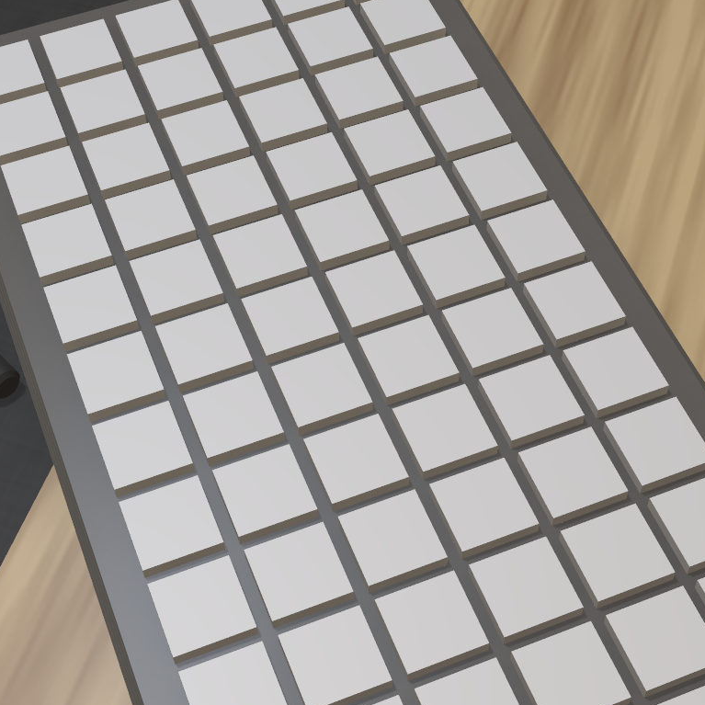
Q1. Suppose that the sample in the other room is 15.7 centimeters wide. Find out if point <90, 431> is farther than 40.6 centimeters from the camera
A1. no

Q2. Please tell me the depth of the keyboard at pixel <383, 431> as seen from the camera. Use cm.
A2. 30 centimeters or so.

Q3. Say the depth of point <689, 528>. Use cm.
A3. About 28.5 centimeters.

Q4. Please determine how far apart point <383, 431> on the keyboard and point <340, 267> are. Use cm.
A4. Roughly 4.3 centimeters in a straight line.

